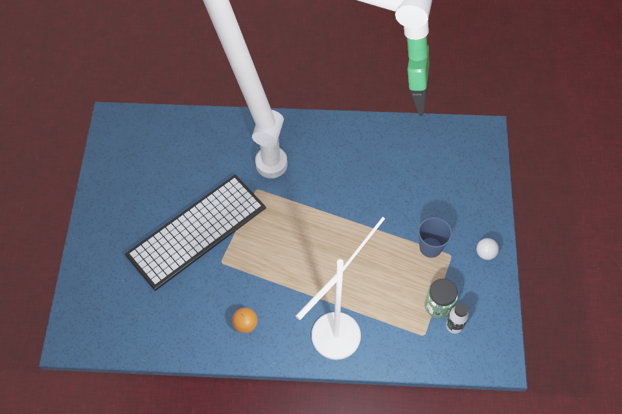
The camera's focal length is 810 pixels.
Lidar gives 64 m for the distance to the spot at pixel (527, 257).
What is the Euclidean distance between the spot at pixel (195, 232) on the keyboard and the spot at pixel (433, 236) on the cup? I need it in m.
about 0.61 m
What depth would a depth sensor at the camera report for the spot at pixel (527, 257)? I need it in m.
Roughly 2.75 m. The 64 m figure must have the wrong number or unit.
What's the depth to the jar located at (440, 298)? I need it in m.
about 1.91 m
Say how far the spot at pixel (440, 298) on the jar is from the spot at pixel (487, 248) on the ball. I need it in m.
about 0.21 m
